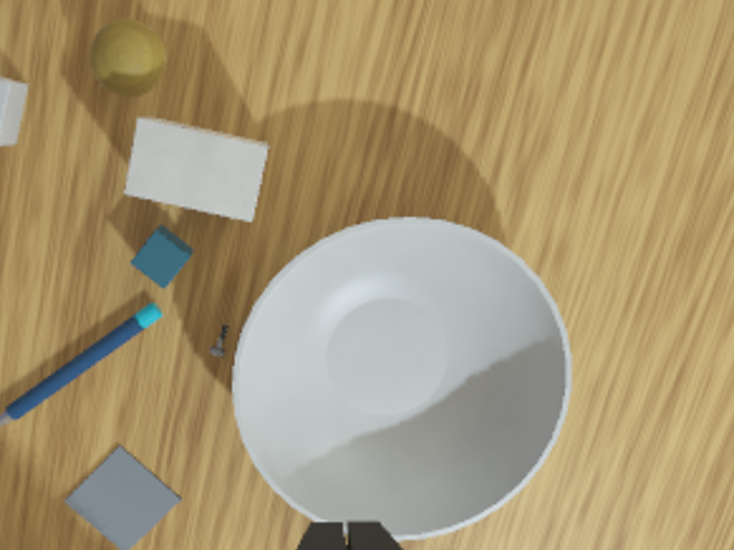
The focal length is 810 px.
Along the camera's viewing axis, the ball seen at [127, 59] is 15.9 in out.
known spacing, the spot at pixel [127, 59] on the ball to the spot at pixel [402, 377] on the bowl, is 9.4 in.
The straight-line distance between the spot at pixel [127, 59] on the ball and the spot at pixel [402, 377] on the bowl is 9.4 in.
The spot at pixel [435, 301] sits 19 in from the camera.
